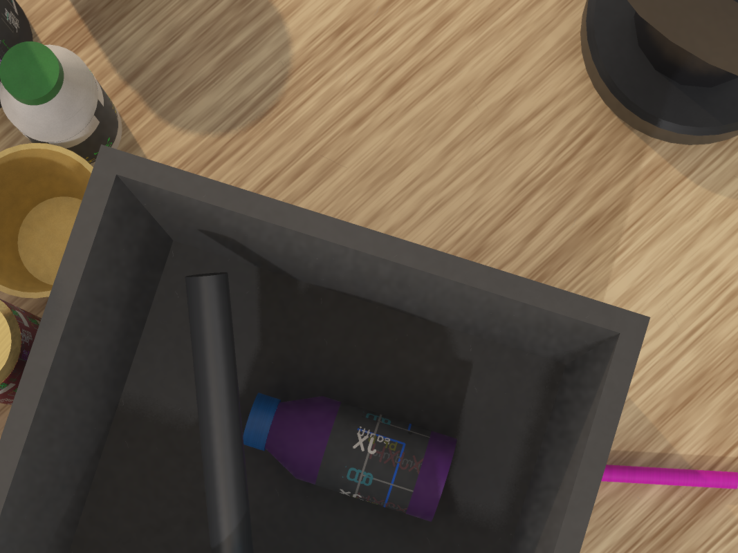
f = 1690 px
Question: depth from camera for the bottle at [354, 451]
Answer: 91.8 centimetres

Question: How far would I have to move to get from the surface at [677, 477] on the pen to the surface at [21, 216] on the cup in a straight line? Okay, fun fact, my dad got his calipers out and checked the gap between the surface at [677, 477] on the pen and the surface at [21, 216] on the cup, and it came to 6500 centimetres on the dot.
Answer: 6500 centimetres can't be right. It looks like about 40.4 centimetres.

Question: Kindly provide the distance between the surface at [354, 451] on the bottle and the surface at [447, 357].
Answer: 9 centimetres

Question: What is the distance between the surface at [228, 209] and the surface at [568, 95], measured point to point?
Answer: 30.2 centimetres

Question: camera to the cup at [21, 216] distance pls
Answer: 97.7 centimetres

